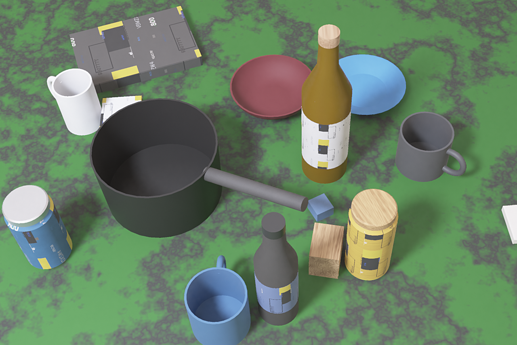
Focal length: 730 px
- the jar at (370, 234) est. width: 0.07 meters
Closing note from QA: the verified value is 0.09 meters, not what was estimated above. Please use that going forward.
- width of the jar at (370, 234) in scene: 0.09 meters
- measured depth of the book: 1.93 meters
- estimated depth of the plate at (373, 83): 1.85 meters
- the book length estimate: 0.31 meters
